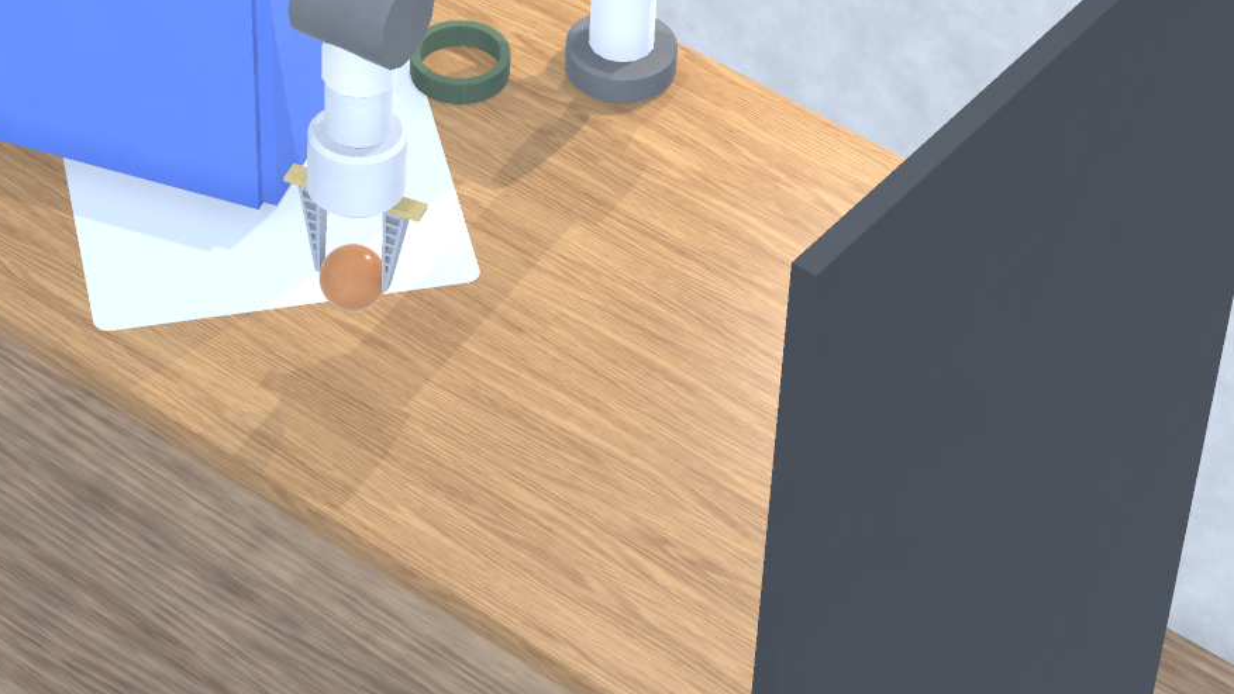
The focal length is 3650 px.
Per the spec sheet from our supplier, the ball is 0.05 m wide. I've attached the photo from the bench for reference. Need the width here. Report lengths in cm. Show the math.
Real size ≈ 5.0 cm (as stated)
So the width is 5.0 cm.
